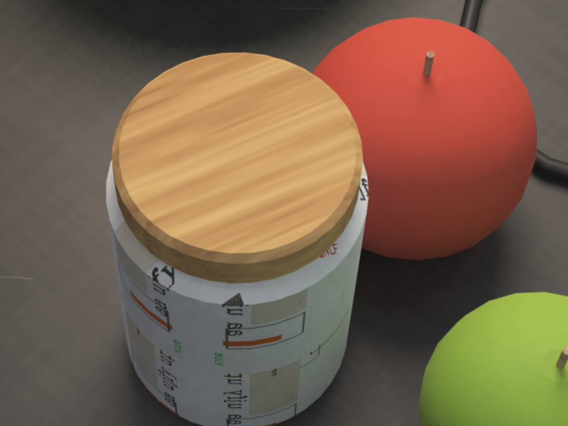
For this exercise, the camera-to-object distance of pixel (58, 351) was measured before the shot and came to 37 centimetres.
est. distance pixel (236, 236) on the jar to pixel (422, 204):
7.2 centimetres
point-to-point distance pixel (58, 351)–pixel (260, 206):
10.1 centimetres
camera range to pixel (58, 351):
37 centimetres
